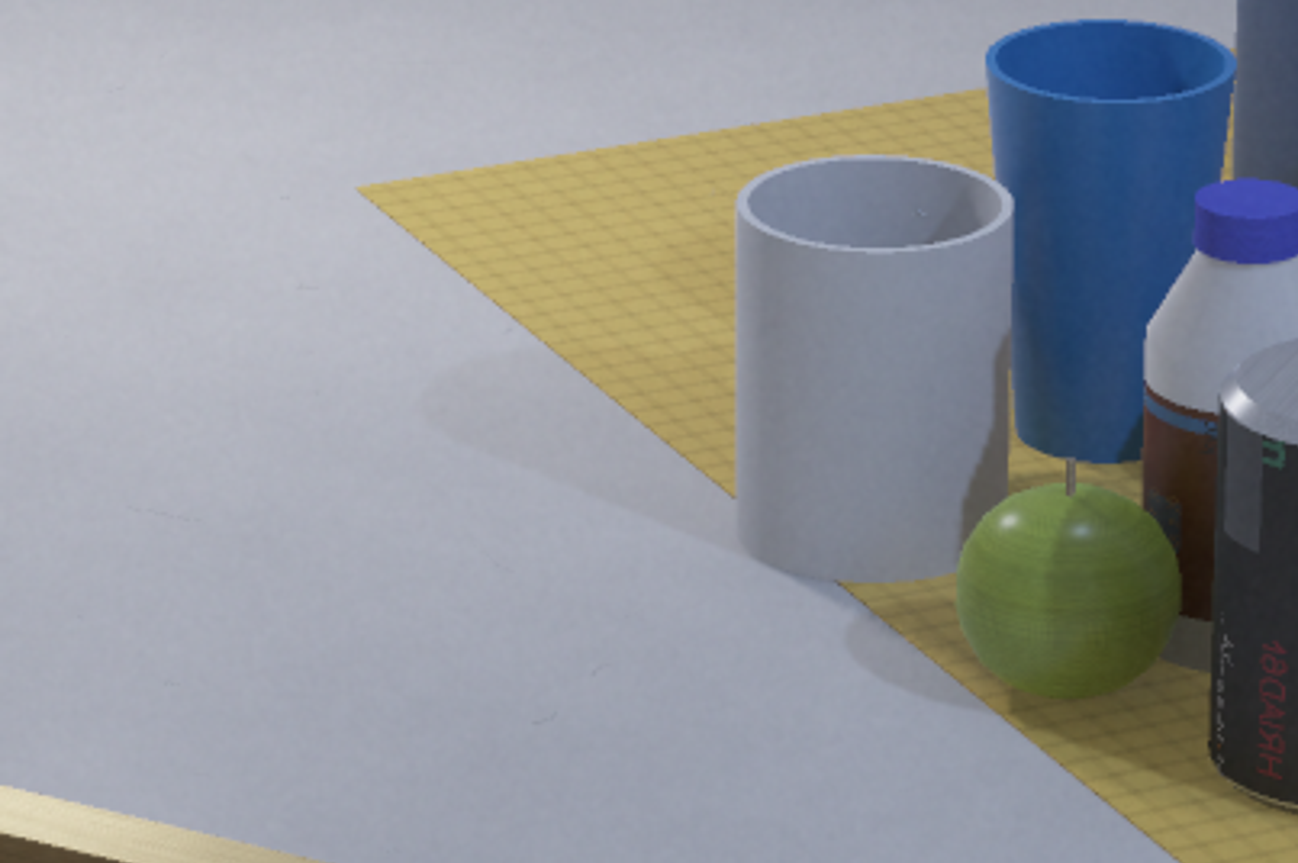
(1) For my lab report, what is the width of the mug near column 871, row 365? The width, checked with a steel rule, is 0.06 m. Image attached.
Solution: 0.06 m.
